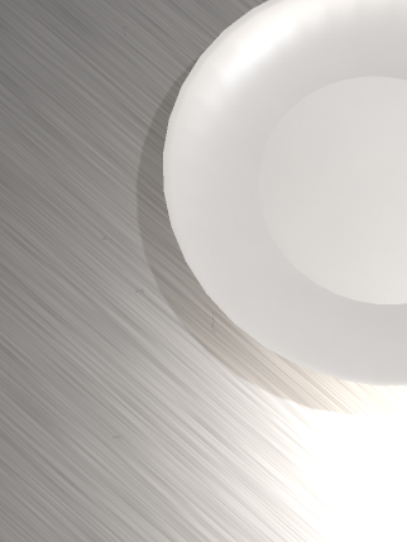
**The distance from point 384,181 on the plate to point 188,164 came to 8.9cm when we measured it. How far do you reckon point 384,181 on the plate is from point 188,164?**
It comes to 8.9cm.

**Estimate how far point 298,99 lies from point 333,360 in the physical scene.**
13cm

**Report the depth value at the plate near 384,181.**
The depth is 104.6cm.

